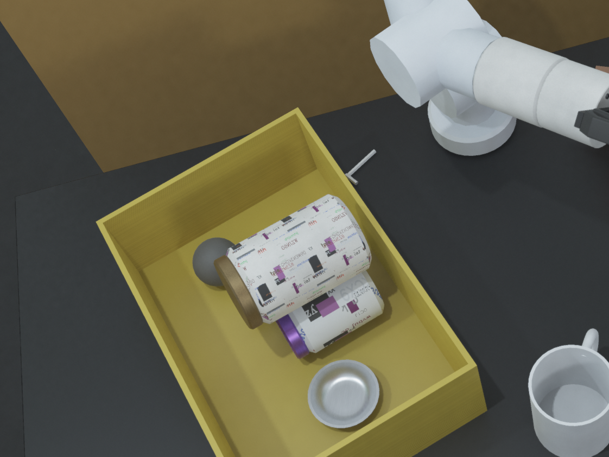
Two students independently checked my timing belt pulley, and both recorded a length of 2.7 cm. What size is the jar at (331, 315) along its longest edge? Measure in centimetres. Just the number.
11
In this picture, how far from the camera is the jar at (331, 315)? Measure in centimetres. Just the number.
122.9
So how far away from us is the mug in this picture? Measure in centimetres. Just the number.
119.6
